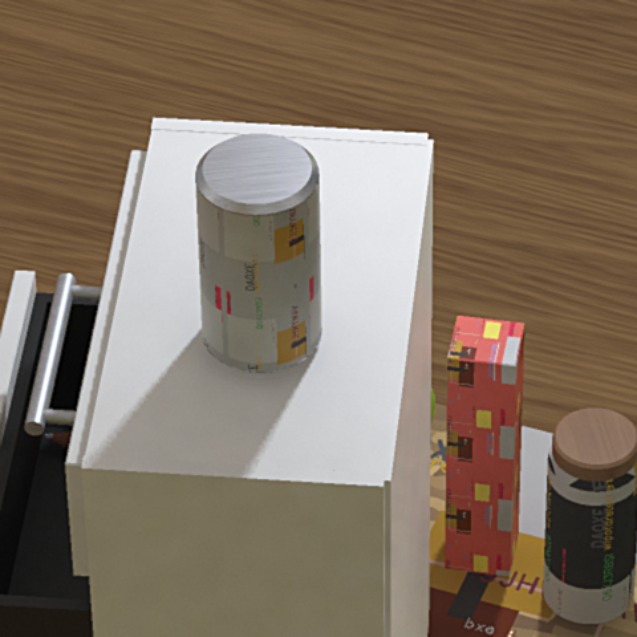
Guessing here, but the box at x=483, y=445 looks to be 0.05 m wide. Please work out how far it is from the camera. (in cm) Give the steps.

Actual size ≈ 4.8 cm
Endpoints: (446, 444), (520, 447)
Size in the image = √((520 - 446)² + (447 - 444)²) = 74 px
Focal length ≈ 4020 px
Depth = focal length × actual size / size in the image = 4020 × 4.8 / 74 = 260.8 cm
